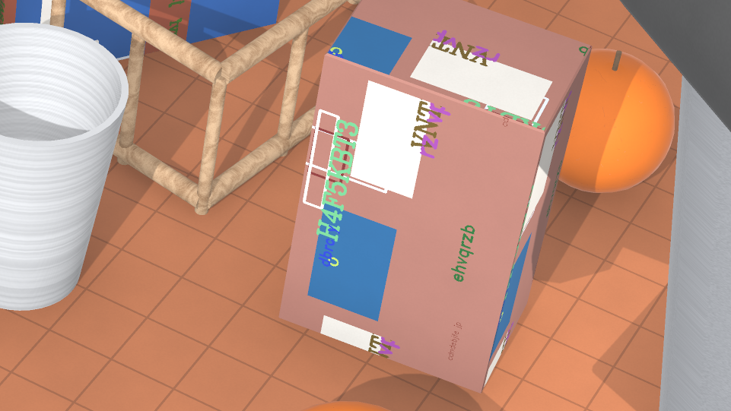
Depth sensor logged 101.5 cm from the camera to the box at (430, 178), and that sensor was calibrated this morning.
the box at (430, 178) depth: 101.5 cm.
